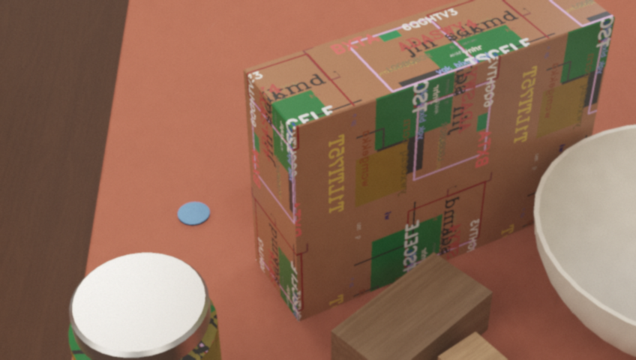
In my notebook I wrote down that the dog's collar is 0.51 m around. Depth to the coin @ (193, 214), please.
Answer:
0.803 m.
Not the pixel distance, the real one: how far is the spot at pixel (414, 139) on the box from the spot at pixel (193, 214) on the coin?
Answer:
0.196 m.
